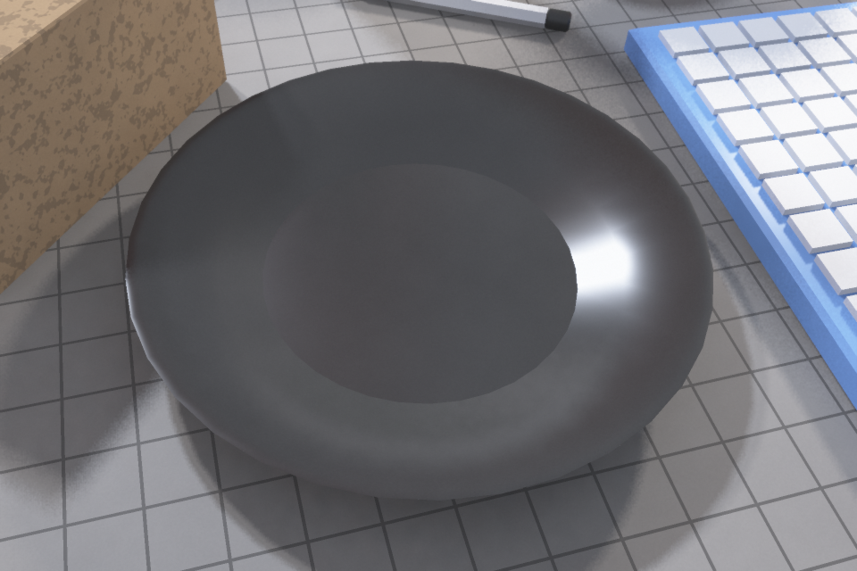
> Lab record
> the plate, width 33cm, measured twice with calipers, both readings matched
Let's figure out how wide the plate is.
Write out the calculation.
Physical size ≈ 33.0 cm (given)
So the width is 33.0 cm.
